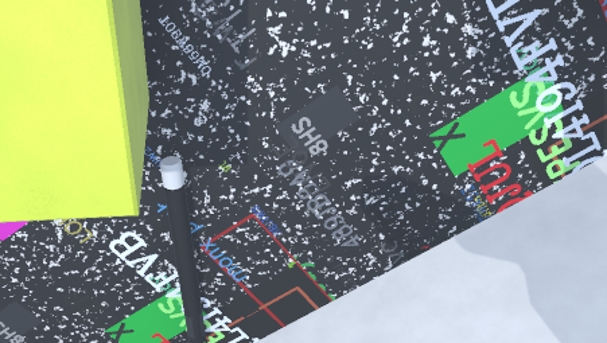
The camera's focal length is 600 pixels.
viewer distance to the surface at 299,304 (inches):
14
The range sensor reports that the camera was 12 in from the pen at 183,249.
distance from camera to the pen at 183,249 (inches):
12
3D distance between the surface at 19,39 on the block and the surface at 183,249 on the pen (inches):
7
